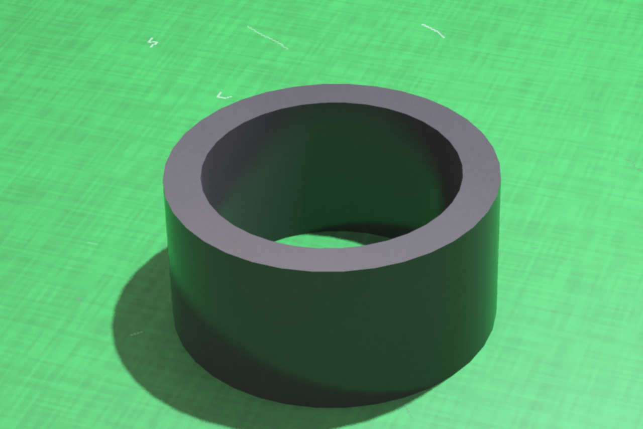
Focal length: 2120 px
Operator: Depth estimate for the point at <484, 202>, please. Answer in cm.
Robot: roughly 60 centimetres
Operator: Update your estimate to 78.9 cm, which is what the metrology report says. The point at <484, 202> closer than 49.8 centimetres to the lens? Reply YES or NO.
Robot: NO
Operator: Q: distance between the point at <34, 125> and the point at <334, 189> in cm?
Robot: roughly 16.2 centimetres
